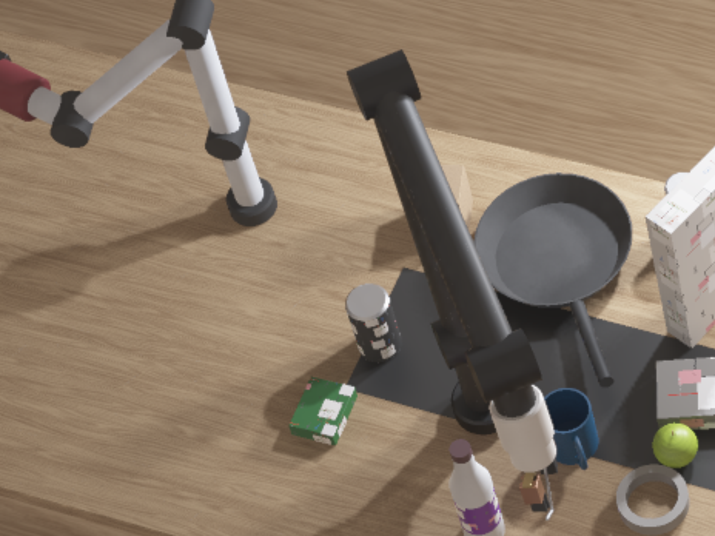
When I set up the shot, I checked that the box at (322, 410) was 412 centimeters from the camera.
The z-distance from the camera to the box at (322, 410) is 412 centimeters.
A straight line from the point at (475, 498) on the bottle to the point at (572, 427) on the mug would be 21 centimeters long.
